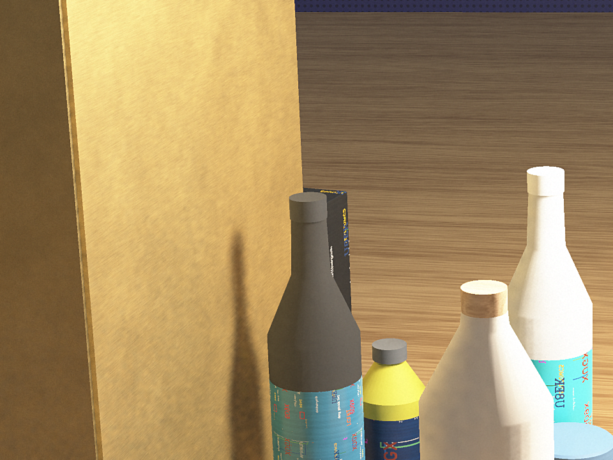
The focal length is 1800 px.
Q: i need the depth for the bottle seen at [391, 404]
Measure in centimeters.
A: 153.1 cm
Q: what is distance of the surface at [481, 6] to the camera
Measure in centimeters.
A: 405.2 cm
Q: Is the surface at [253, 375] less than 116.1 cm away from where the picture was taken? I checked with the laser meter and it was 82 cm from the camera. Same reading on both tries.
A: yes
